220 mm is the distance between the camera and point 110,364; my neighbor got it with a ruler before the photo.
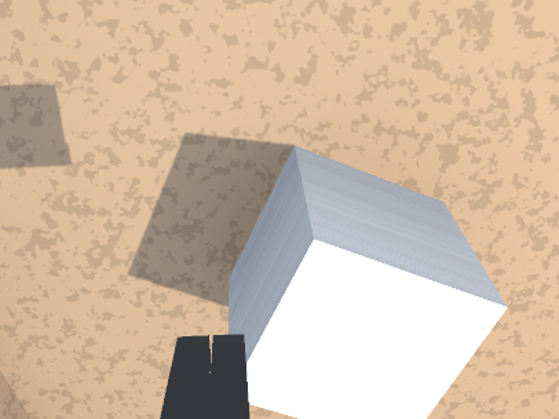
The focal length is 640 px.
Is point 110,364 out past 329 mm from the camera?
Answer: No
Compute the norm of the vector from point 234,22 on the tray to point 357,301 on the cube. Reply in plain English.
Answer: 77 mm
